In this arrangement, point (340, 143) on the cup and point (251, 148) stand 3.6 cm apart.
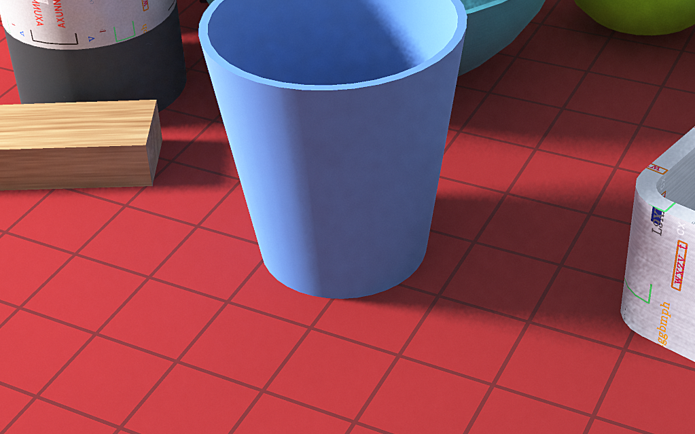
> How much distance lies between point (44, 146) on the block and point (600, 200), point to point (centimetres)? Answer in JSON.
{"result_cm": 23.9}
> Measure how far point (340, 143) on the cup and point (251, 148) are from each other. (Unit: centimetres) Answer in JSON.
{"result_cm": 3.6}
